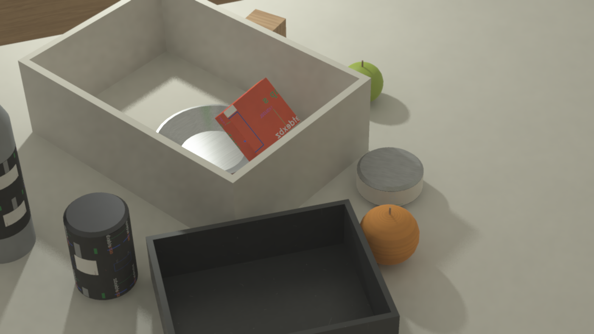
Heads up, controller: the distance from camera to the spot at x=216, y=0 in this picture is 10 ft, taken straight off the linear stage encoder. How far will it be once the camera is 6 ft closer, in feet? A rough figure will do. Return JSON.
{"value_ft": 4}
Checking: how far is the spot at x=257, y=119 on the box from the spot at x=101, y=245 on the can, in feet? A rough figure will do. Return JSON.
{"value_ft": 1}
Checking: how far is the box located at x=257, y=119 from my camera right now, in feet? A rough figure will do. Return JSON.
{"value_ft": 5}
